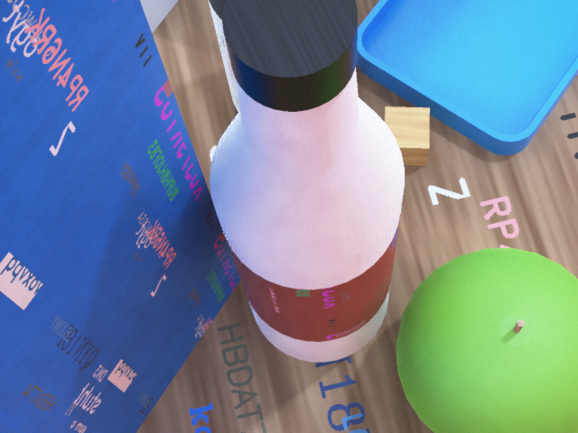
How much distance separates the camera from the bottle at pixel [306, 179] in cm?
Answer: 26.8 centimetres.
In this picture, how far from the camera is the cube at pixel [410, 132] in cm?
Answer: 44.1 centimetres.
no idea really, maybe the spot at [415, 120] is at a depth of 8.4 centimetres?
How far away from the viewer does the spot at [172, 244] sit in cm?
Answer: 33.7 centimetres.
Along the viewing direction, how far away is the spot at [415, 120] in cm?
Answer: 44.3 centimetres.
